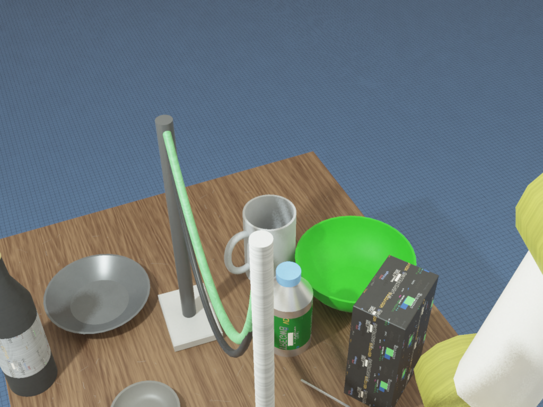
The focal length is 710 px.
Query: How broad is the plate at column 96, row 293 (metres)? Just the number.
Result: 0.142
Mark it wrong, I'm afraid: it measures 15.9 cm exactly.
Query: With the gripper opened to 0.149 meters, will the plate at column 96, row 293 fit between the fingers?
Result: no
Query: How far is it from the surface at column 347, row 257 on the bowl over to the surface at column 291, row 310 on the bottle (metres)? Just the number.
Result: 0.231
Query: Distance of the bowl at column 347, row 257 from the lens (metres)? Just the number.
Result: 1.156
